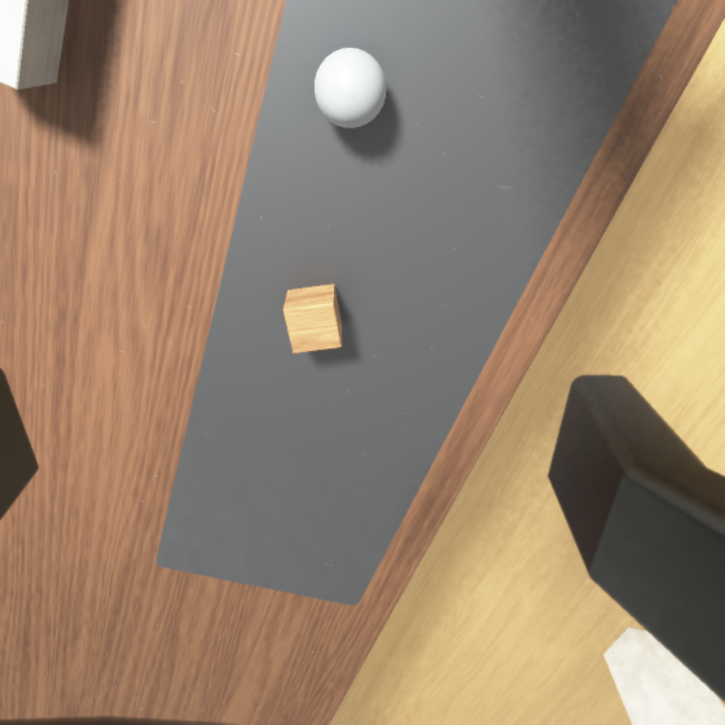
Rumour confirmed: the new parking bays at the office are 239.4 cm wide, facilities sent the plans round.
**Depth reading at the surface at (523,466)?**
159.8 cm

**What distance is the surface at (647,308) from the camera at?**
135.1 cm

